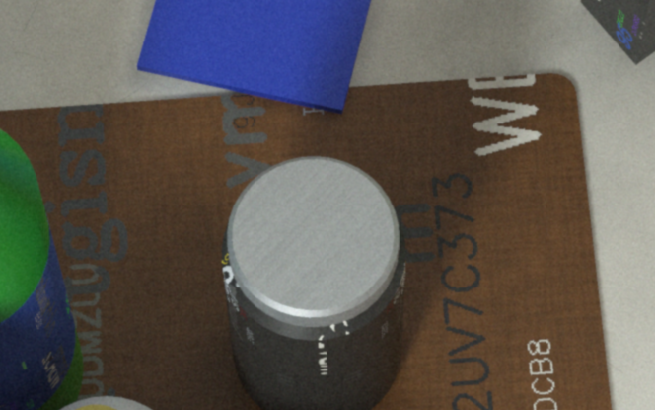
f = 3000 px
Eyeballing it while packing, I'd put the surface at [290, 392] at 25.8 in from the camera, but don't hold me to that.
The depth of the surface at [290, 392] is 47.4 in.
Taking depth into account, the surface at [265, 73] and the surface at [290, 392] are 6.6 in apart.
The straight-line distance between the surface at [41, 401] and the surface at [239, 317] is 3.9 in.
